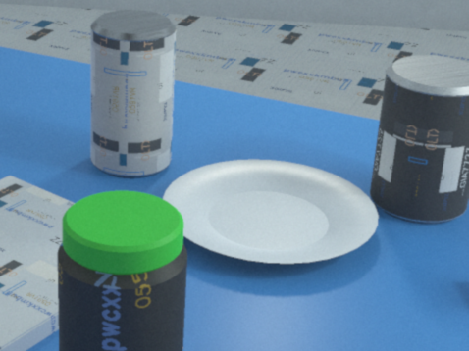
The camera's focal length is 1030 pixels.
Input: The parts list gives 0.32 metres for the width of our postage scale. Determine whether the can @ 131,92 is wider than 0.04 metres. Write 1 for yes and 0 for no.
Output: 1
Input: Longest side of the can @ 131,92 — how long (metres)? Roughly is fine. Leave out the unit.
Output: 0.13
